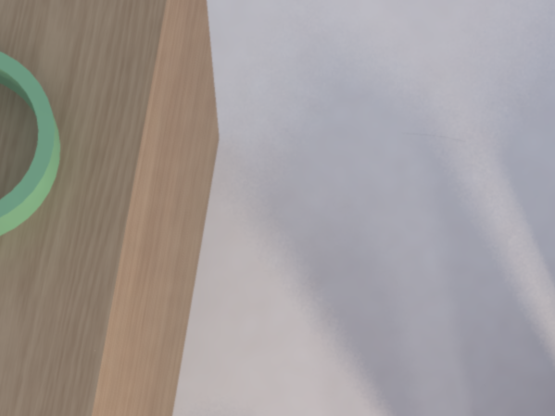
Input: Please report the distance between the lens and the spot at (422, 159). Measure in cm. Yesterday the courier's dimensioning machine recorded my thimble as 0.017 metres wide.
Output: 136.9 cm
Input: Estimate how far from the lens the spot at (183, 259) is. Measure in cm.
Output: 123.1 cm
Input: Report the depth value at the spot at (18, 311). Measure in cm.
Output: 89 cm
